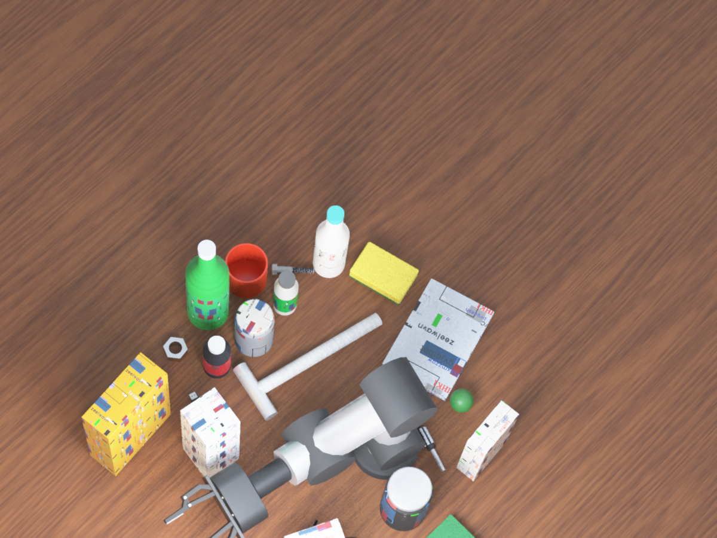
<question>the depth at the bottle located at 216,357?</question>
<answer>around 337 cm</answer>
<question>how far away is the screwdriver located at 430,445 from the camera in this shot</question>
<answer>around 342 cm</answer>
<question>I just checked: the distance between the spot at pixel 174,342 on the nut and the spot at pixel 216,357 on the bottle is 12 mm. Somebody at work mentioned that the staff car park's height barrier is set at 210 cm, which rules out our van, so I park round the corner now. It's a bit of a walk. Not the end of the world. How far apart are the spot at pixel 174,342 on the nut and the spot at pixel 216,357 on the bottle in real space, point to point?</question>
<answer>12 mm can't be right. It looks like about 12 cm.</answer>
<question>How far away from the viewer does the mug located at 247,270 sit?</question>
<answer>around 353 cm</answer>
